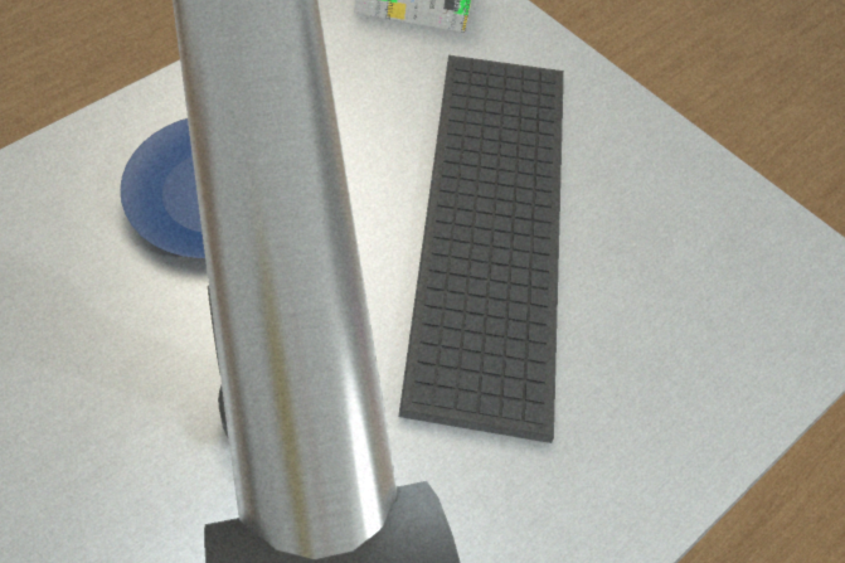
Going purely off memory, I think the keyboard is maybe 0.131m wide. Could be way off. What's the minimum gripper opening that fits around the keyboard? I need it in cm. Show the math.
Depth: about 85.2 cm
Endpoints: (424, 238), (558, 257)
Apparent span = sqrt((558 - 424)^2 + (257 - 238)^2) = 135 px
Focal length: about 890 px
Actual span = depth * apparent span / focal length = 85.2 * 135 / 890 = 12.9 cm
